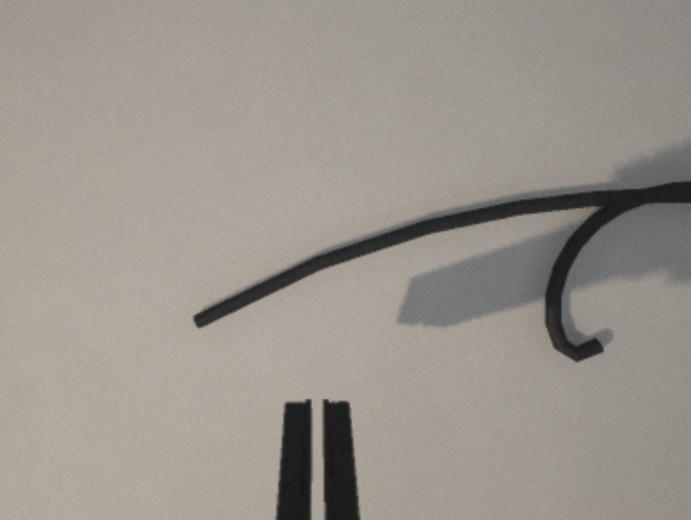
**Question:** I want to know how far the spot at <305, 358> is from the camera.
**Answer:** Depth: 0.161 metres.

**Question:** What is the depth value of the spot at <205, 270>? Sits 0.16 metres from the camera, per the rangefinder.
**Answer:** The camera is 0.16 metres from the spot at <205, 270>.

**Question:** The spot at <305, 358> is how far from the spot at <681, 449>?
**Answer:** Straight line: 0.105 metres.

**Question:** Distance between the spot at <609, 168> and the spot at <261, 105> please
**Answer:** 0.101 metres

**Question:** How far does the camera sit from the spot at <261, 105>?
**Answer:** That's 0.16 metres.

